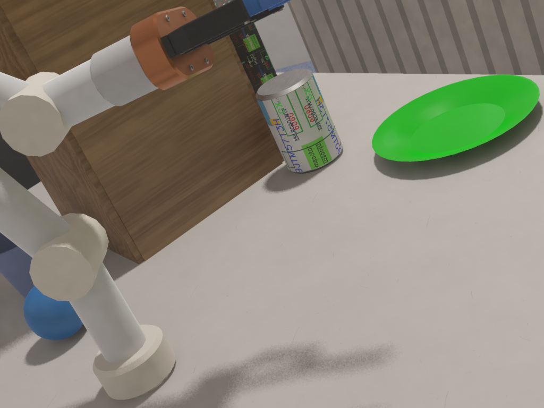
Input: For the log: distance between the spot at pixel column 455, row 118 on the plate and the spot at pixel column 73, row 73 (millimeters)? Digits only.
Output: 482
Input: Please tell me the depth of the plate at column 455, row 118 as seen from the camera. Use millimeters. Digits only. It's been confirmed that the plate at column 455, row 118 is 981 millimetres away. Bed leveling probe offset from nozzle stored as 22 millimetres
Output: 981
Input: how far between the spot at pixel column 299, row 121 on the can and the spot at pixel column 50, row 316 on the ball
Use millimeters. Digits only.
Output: 358
